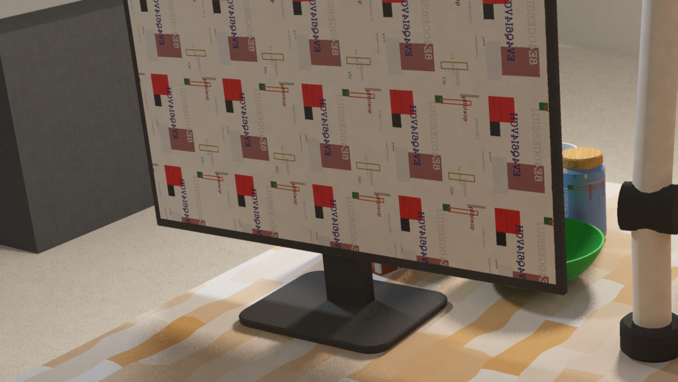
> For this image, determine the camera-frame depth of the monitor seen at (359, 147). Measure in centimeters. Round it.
131
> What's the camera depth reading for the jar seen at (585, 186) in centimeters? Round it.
152
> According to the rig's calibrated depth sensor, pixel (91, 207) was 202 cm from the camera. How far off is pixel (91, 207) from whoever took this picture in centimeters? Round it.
202
